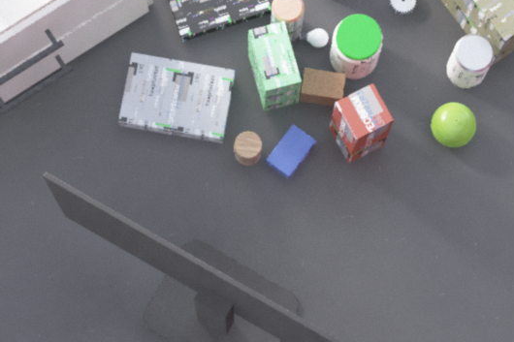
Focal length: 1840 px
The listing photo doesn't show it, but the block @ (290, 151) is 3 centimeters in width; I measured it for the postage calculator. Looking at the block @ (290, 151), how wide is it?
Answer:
3 centimeters.
